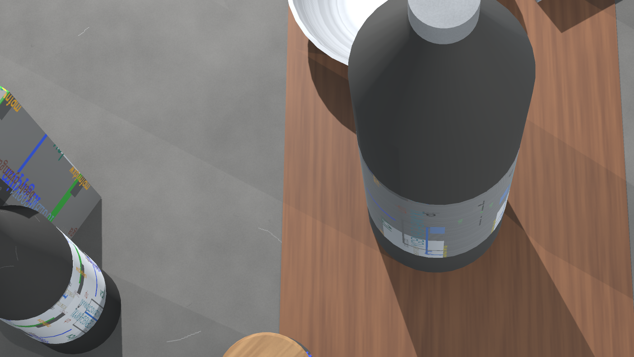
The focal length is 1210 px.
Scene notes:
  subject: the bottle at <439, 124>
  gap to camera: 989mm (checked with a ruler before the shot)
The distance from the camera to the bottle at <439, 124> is 989mm.
